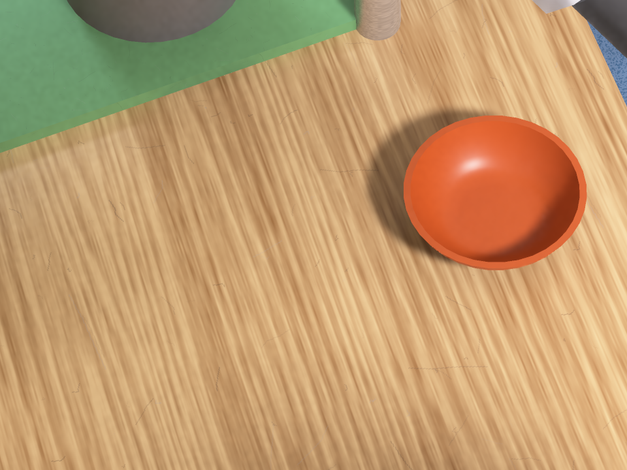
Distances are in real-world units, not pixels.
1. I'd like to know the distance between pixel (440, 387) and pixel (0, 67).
9.9 inches
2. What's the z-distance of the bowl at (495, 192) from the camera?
43.2 inches
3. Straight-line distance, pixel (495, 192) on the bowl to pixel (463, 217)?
0.8 inches
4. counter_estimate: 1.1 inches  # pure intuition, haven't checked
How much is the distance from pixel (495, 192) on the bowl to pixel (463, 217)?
0.8 inches
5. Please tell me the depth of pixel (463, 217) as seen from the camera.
43 inches
